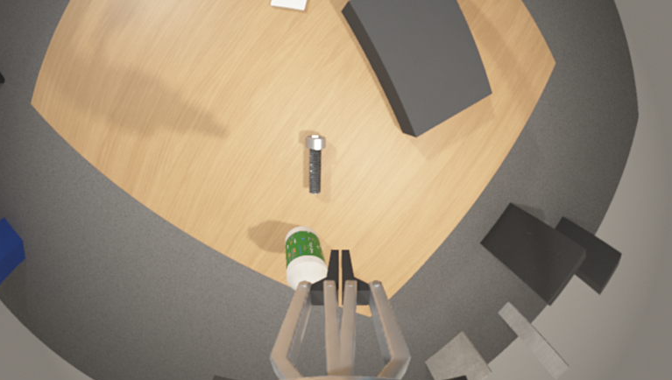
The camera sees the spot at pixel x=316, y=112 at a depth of 36 cm.
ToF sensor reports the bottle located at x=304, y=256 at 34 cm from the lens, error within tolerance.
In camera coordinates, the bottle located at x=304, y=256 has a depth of 34 cm.
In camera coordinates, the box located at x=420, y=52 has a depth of 30.7 cm.
